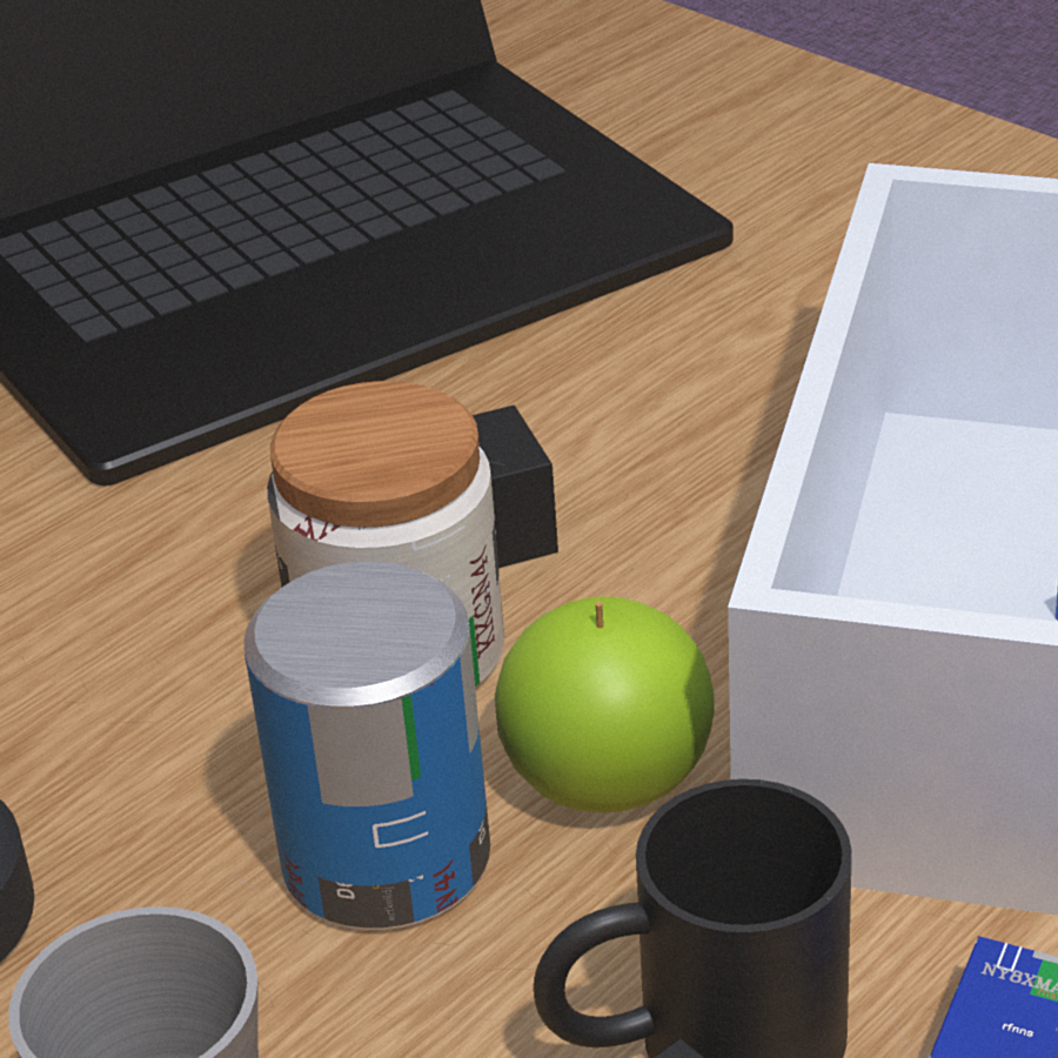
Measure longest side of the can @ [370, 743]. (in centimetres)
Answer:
Roughly 12.6 centimetres
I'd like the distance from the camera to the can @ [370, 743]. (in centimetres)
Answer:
Roughly 79.8 centimetres
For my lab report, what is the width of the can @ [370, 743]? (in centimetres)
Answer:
Roughly 7.2 centimetres
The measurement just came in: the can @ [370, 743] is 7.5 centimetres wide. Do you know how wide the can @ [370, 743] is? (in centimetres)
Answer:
7.5 centimetres
